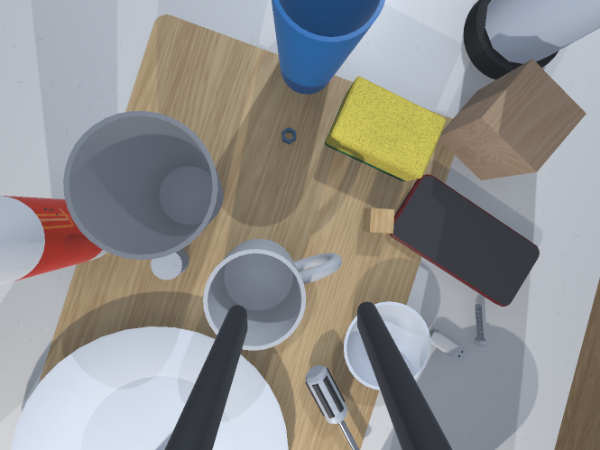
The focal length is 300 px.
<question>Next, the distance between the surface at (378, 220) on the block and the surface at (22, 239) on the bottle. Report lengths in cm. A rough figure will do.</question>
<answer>25 cm.</answer>
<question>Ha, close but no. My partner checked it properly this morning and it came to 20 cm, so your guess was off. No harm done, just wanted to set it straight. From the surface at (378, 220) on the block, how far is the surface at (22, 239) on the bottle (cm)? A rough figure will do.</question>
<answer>20 cm.</answer>
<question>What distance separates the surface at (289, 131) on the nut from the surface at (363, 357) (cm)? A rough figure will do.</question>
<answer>18 cm.</answer>
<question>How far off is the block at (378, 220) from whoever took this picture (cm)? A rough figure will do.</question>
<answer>22 cm.</answer>
